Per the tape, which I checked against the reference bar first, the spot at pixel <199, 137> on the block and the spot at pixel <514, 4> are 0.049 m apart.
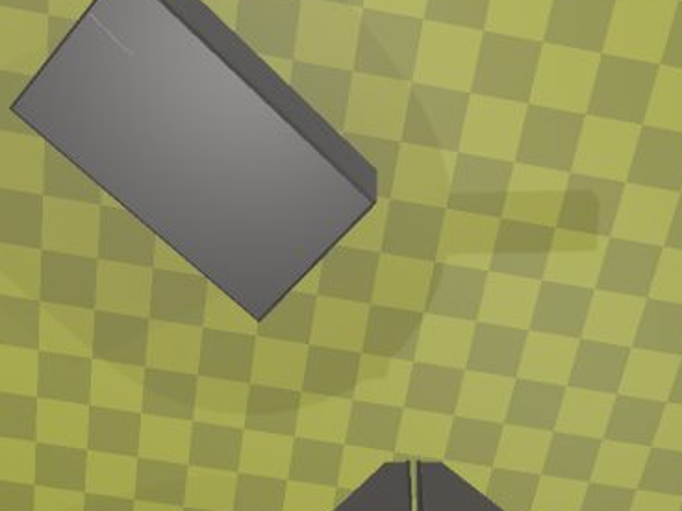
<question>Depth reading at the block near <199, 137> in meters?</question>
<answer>0.089 m</answer>
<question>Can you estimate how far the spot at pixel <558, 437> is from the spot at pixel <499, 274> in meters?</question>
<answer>0.031 m</answer>
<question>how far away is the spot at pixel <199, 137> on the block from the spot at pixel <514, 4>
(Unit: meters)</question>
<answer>0.049 m</answer>
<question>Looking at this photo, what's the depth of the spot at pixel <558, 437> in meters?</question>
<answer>0.124 m</answer>
